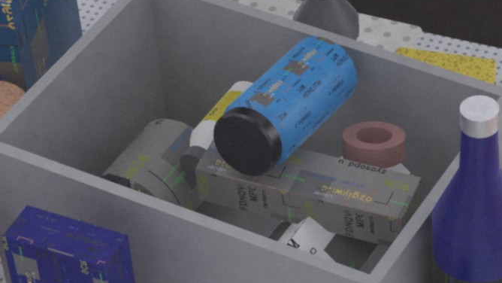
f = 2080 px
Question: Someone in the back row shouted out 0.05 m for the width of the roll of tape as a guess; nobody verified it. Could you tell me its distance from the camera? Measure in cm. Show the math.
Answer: Real size ≈ 5.4 cm
Opposite edges: (342, 142), (404, 146)
Apparent size = √((404 - 342)² + (146 - 142)²) = 62 px
Distance from the camera = focal length · real size / apparent size = 2080 · 5.4 / 62 = 181.2 cm
